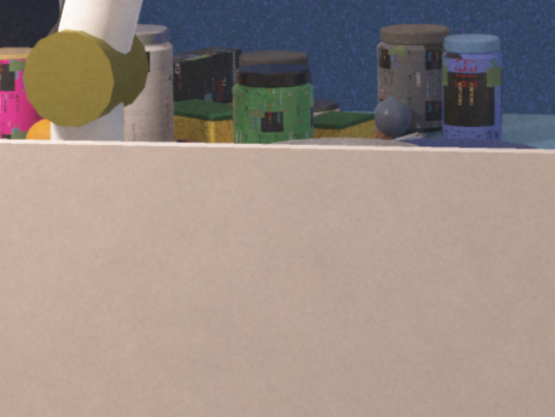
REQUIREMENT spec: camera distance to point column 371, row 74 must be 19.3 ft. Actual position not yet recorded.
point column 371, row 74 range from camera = 21.6 ft.
